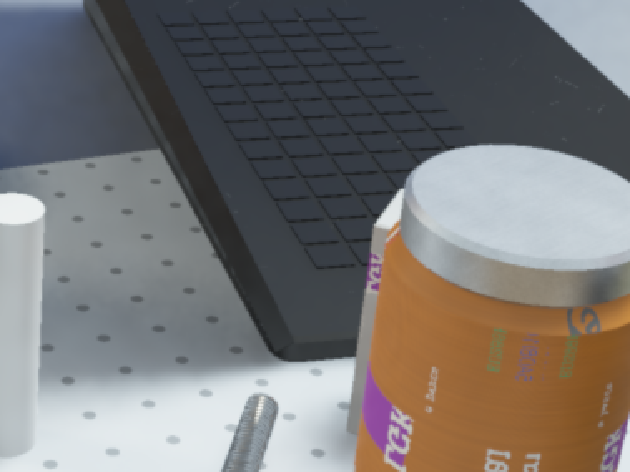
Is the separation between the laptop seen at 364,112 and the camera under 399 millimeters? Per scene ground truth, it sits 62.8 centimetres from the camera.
No
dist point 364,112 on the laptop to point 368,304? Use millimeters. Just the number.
188
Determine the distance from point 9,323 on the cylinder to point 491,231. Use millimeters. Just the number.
132
